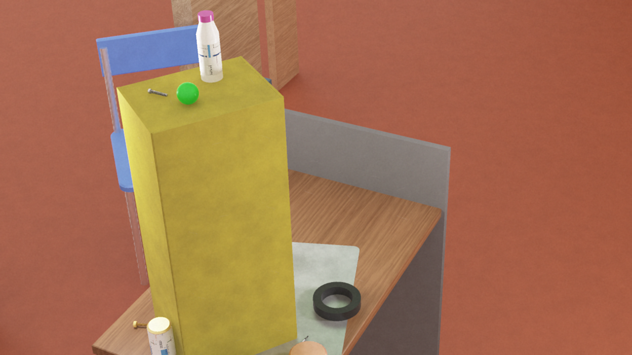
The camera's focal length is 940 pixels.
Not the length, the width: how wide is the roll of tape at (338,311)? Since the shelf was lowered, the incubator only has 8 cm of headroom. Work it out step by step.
Distance ~ 224.4 cm
Edge pixels: (313, 301), (360, 301)
Size in pixels = 360 - 313 = 47 px
Real size = distance * size in pixels / focal length = 224.4 * 47 / 940 = 11.2 cm
